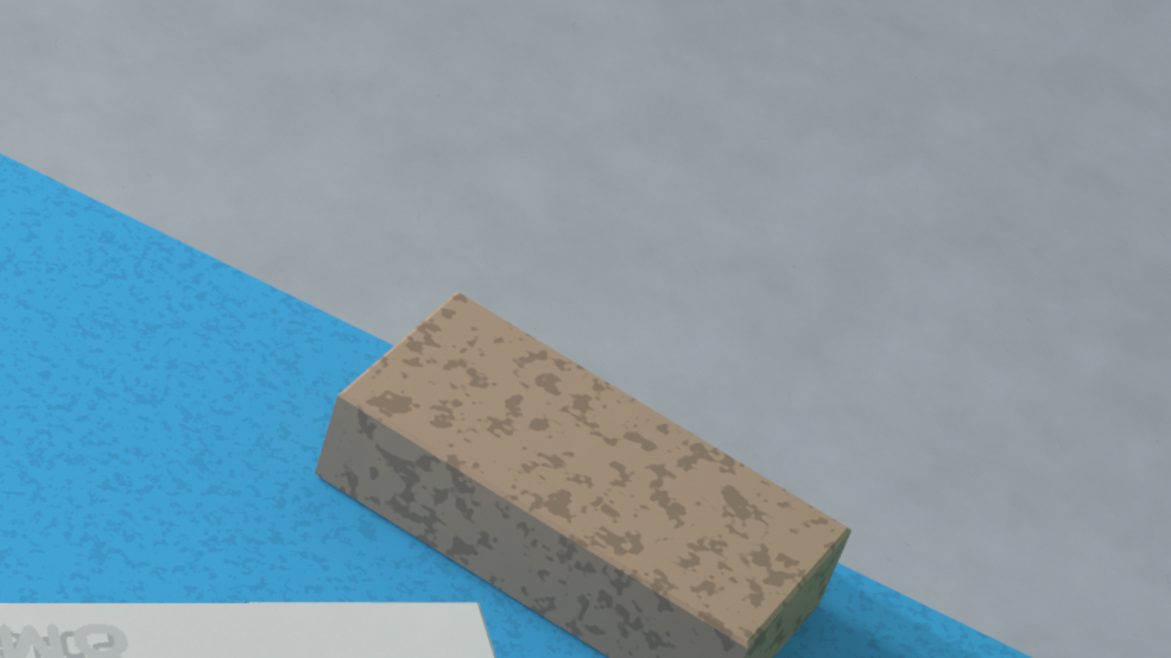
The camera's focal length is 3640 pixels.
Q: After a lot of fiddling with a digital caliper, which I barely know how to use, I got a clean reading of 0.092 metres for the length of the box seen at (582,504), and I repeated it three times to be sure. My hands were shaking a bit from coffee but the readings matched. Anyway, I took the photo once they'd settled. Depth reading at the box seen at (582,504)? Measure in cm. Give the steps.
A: Physical size ≈ 9.2 cm, as given
Edge pixels: (368, 368), (794, 633)
Apparent size = sqrt((794 - 368)^2 + (633 - 368)^2) = 502 px
Distance from the camera = focal length * physical size / apparent size = 3640 * 9.2 / 502 = 66.7 cm
